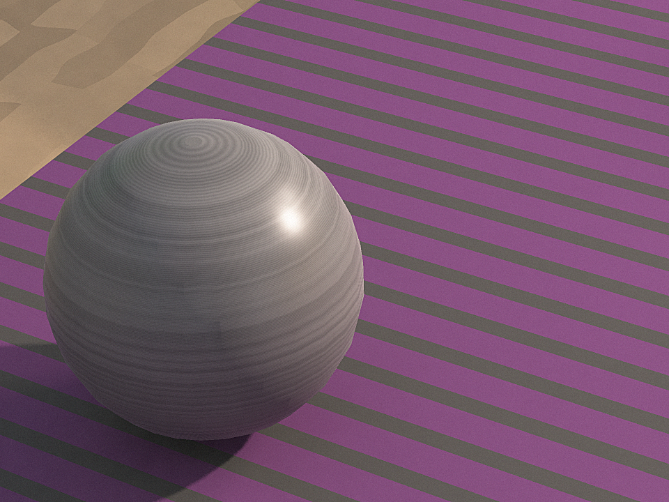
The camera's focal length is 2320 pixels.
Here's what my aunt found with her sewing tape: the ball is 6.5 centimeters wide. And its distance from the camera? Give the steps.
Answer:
True size = 6.5 cm (as stated)
Opposite edges: (61, 208), (347, 351)
Size in pixels = √((347 - 61)² + (351 - 208)²) = 320 px
Distance = focal length × true size / size in pixels = 2320 × 6.5 / 320 = 47.1 cm
